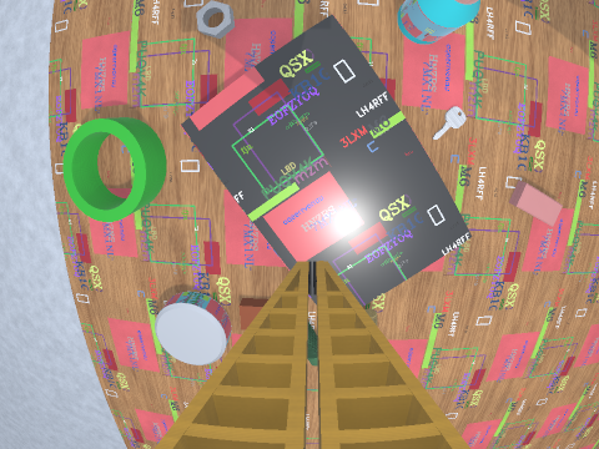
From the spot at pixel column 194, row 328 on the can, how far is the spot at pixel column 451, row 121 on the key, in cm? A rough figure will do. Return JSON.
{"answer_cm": 34}
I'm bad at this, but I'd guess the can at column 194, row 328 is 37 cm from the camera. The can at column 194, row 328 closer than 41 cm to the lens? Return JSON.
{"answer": true}
